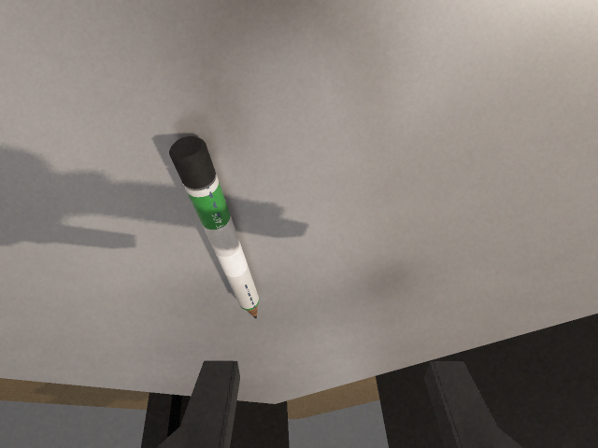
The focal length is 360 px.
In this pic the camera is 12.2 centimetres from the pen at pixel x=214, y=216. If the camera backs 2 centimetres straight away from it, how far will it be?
14.2 centimetres
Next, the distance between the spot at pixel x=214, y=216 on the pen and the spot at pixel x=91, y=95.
Roughly 4.9 centimetres
